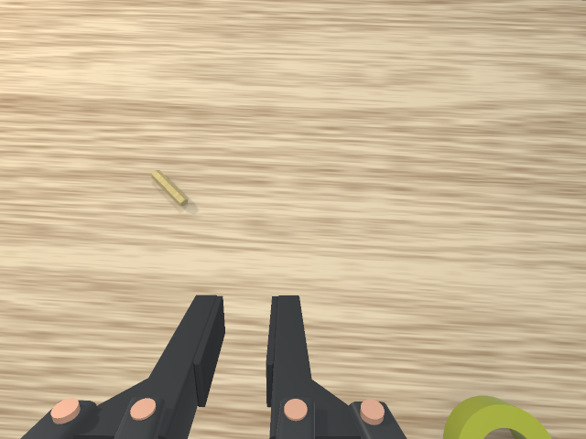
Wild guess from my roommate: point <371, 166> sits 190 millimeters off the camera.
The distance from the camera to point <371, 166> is 250 millimeters.
